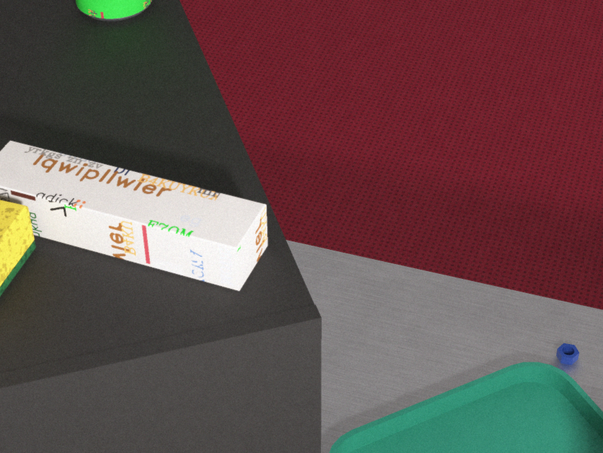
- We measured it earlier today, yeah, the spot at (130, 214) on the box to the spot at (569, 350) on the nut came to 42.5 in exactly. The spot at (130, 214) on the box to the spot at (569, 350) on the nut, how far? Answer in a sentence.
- From the spot at (130, 214) on the box to the spot at (569, 350) on the nut it is 42.5 in.
